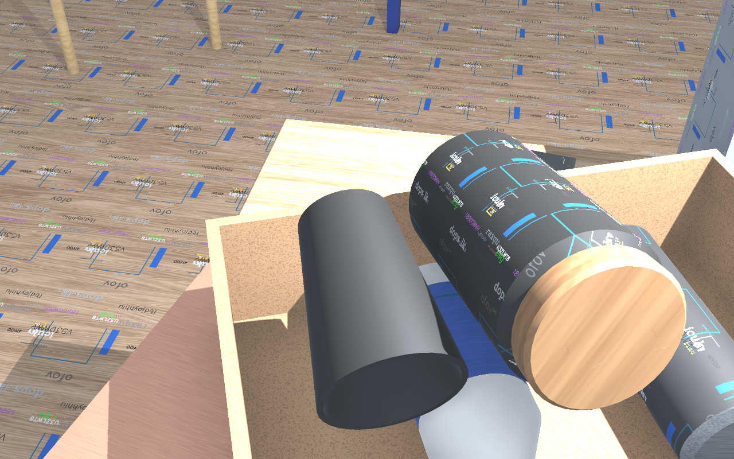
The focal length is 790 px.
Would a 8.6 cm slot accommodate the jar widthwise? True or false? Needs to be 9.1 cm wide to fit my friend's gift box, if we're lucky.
True.
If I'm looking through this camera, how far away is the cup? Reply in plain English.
The cup has a depth from the camera of 31.7 cm.
